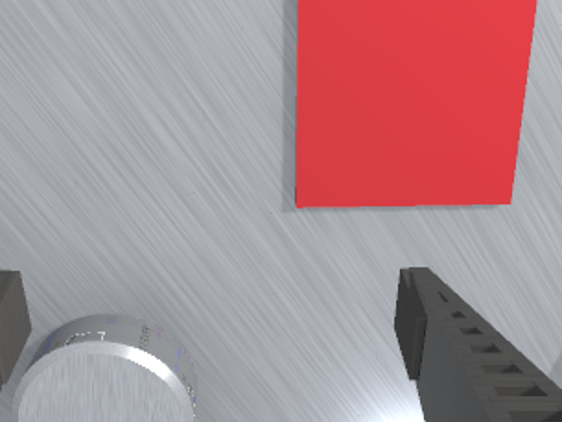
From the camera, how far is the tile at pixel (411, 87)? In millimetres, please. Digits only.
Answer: 299
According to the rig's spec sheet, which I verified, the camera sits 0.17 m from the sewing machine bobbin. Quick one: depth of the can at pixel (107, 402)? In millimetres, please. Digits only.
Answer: 312
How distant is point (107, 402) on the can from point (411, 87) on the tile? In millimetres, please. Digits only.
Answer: 196
